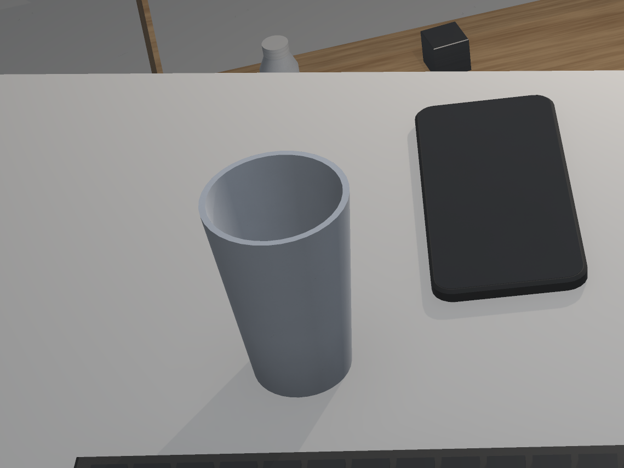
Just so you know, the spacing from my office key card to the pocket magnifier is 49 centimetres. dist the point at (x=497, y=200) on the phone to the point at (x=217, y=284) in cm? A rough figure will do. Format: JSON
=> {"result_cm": 15}
